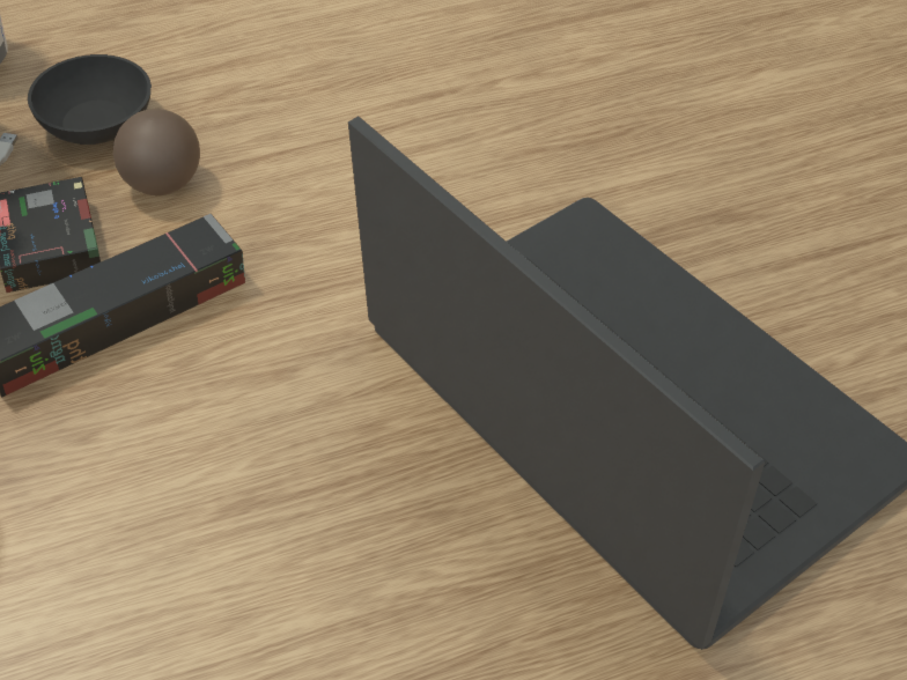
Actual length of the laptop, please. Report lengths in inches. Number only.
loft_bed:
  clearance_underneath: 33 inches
12.7
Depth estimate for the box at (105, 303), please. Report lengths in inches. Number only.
35.3
